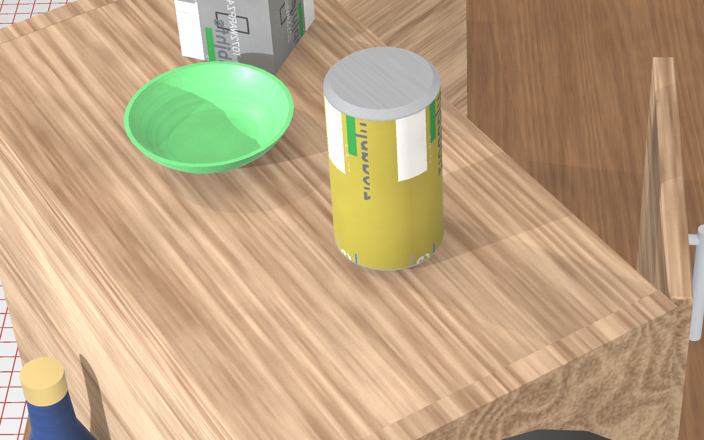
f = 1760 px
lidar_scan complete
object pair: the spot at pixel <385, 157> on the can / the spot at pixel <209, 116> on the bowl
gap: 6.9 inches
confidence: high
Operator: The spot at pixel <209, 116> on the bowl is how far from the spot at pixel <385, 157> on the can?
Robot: 6.9 inches.
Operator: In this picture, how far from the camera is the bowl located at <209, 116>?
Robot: 37.7 inches.
